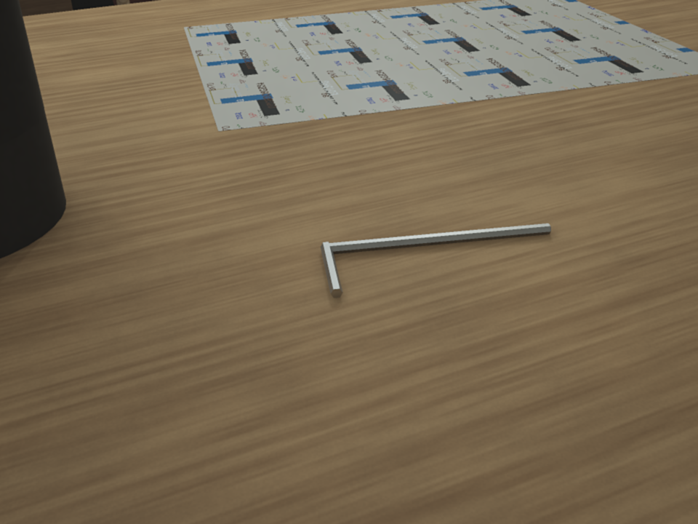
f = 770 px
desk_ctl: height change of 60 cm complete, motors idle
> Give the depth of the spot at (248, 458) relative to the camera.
The camera is 19.2 cm from the spot at (248, 458).
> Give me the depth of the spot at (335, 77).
That's 44.8 cm.
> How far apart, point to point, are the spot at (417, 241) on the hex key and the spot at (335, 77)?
Estimated: 20 cm.
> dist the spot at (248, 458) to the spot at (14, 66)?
approx 16.5 cm
